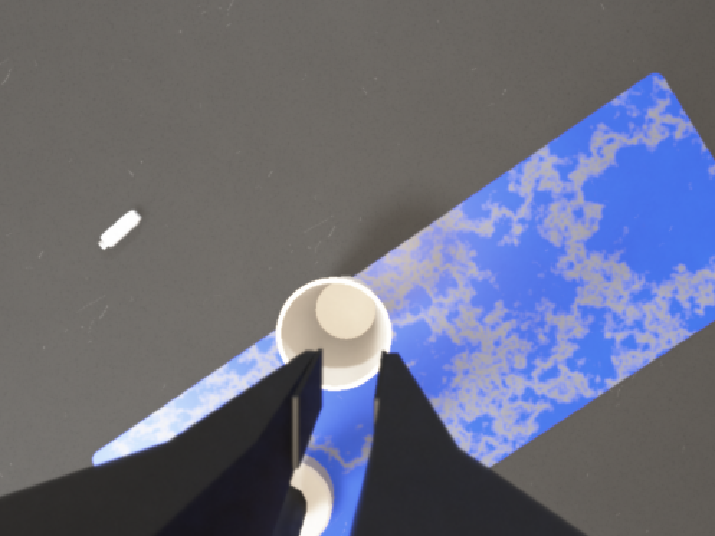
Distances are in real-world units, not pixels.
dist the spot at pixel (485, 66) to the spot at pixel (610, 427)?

about 36 cm

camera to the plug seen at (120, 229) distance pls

about 53 cm

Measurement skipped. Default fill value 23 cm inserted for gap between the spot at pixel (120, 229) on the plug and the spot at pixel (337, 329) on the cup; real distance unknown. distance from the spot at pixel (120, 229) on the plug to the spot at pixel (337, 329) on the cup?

about 22 cm

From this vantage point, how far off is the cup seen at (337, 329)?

about 52 cm

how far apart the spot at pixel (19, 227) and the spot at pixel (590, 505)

about 60 cm

